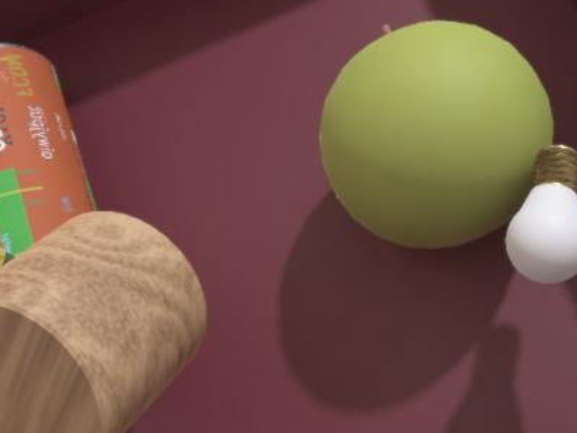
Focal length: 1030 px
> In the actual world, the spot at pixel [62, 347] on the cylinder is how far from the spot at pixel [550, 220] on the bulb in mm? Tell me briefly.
Looks like 136 millimeters.
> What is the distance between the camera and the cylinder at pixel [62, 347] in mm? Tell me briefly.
About 257 millimeters from the camera.
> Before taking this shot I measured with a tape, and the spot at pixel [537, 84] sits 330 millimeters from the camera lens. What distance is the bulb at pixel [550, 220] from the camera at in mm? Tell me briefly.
The depth is 299 millimeters.
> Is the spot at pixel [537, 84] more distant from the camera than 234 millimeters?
Yes.
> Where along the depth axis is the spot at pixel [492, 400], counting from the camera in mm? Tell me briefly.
357 millimeters from the camera.
